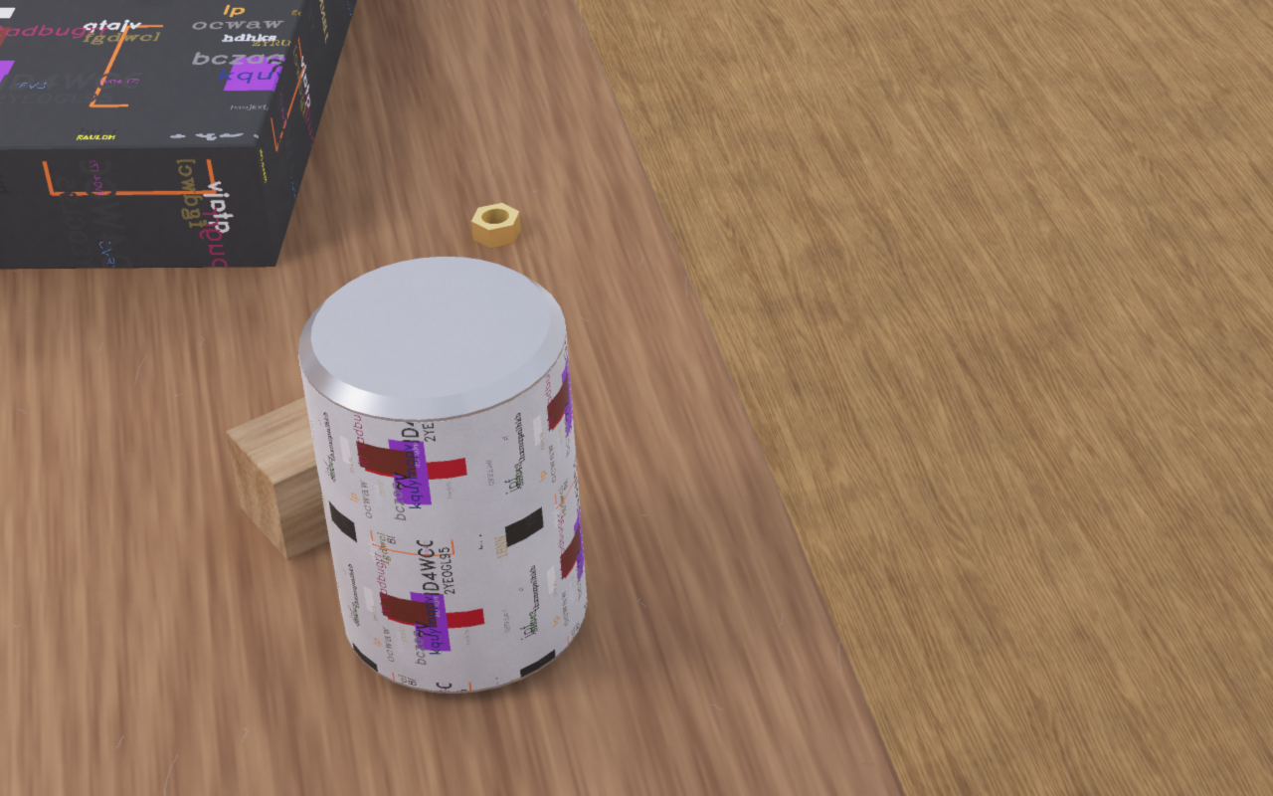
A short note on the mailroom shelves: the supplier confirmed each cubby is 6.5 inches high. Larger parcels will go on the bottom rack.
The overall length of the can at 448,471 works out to 5 inches.
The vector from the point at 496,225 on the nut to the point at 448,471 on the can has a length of 9.9 inches.
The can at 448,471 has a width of 2.8 inches.
